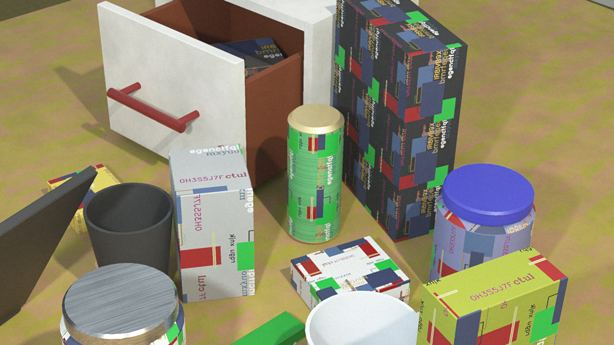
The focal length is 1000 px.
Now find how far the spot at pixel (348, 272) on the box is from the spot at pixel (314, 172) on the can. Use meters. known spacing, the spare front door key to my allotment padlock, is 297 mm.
0.1
